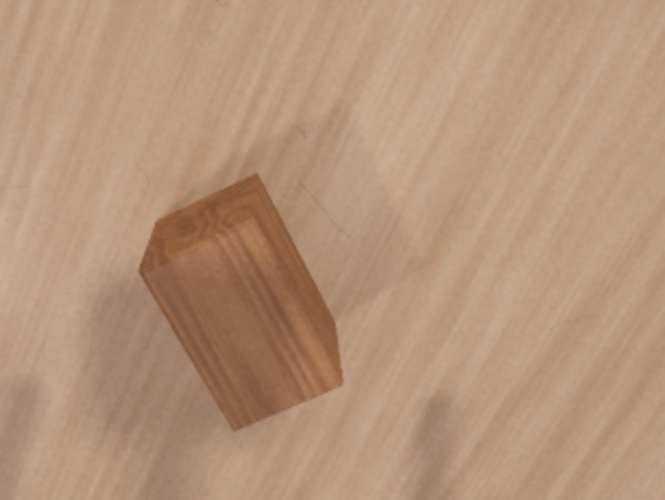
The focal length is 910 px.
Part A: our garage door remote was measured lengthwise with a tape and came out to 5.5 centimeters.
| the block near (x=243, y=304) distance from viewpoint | 22.1 centimeters. |
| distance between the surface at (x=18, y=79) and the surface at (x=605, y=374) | 18.7 centimeters. |
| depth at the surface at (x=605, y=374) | 27.8 centimeters. |
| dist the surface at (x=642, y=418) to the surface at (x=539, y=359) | 3.9 centimeters. |
